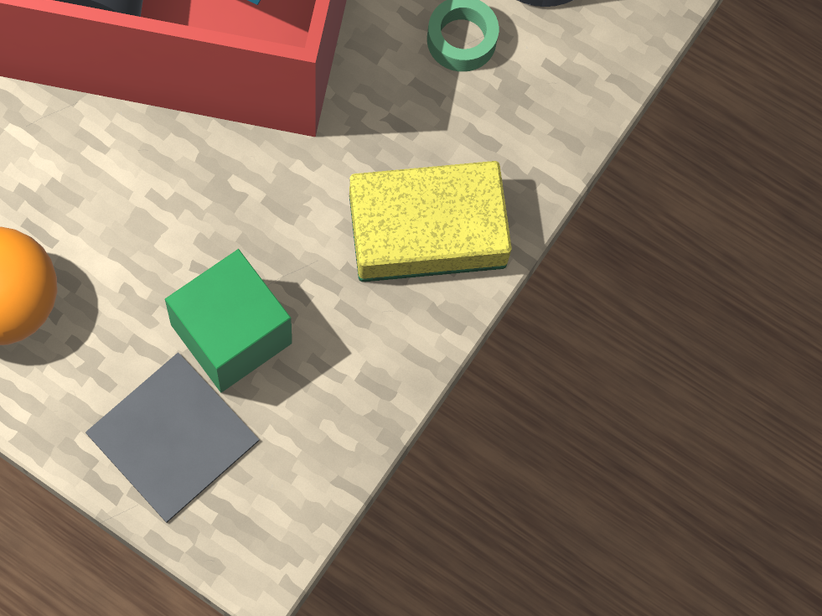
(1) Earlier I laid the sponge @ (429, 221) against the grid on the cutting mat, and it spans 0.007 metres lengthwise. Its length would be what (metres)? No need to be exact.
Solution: That 0.007 metres doesn't fit this picture. I'd estimate 0.1 metres.
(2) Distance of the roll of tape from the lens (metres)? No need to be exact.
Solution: 1.3 metres
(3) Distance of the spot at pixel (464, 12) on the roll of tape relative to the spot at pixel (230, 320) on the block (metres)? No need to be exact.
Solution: 0.3 metres
